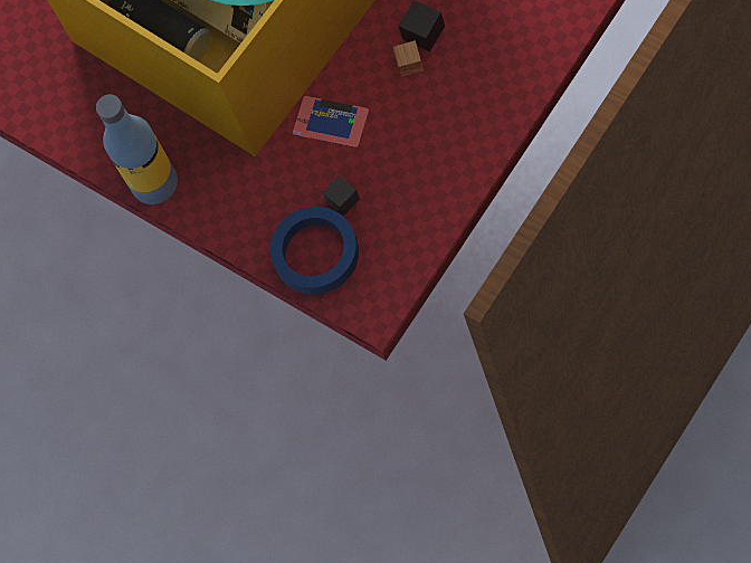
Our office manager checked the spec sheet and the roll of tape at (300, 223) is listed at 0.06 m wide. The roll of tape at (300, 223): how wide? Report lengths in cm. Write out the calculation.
Real span ≈ 6.0 cm (given)
There's nothing to calculate: the width is 6.0 cm.
